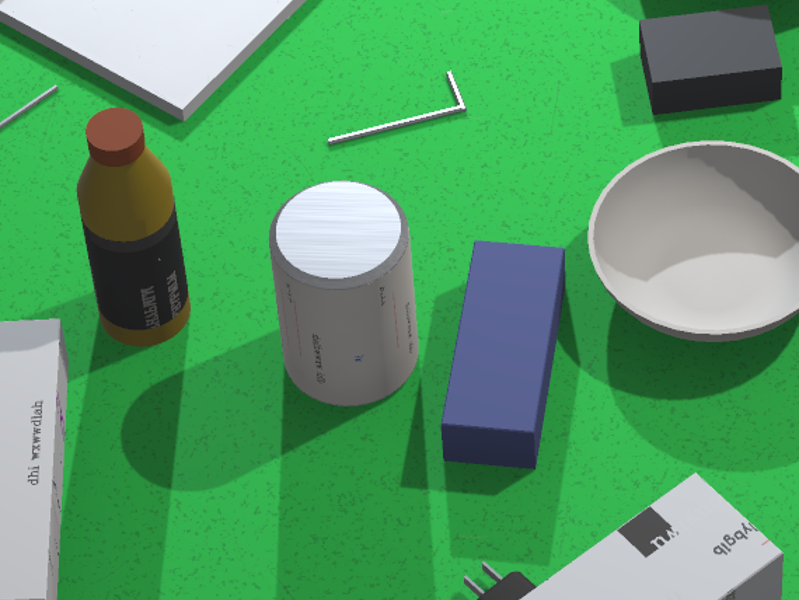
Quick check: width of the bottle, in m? around 0.05 meters
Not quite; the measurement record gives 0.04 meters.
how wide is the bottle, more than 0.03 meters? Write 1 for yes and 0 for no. 1
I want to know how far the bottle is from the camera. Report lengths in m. around 1.62 meters
